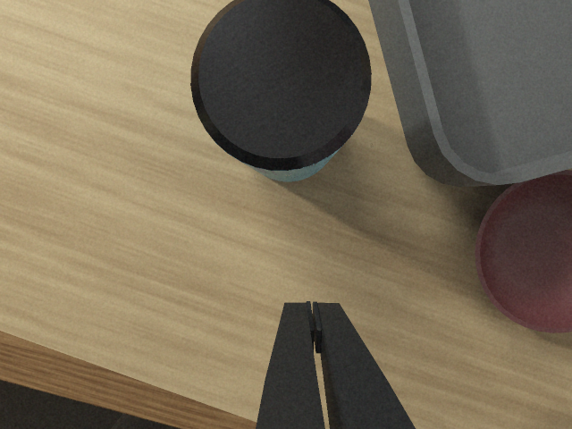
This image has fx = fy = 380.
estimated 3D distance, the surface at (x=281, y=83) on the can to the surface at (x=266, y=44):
1.5 centimeters
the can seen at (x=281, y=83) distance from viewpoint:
13.3 centimeters
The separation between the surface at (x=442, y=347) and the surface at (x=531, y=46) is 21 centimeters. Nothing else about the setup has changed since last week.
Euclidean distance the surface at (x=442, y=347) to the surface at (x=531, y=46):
21 centimeters
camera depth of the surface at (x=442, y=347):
26.3 centimeters
